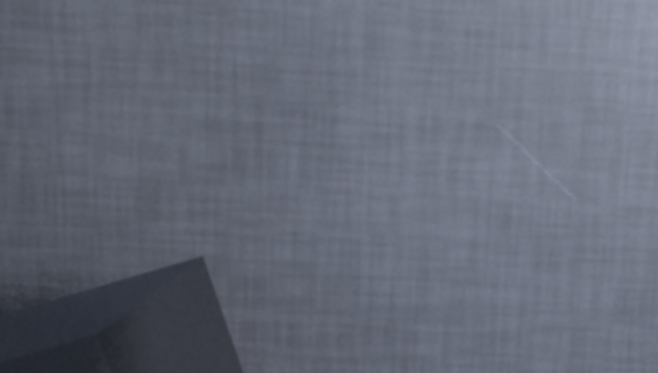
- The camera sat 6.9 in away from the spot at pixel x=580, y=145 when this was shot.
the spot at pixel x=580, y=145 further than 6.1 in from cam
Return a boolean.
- true
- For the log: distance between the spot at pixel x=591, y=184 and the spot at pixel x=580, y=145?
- I get 0.5 in.
